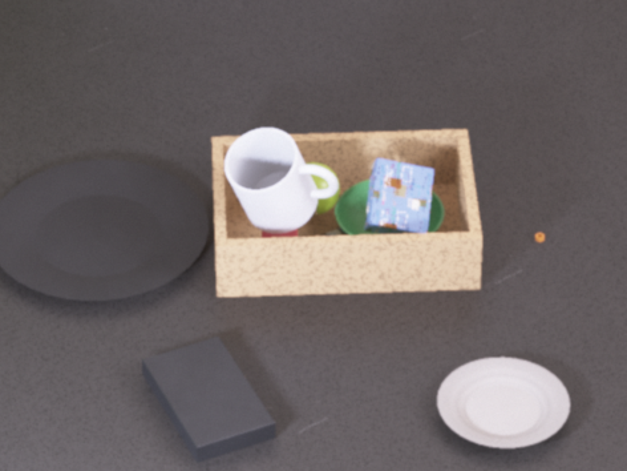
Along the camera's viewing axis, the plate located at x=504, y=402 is 3.24 m out.
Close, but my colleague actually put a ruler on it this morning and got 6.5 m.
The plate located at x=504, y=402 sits 6.5 m from the camera.
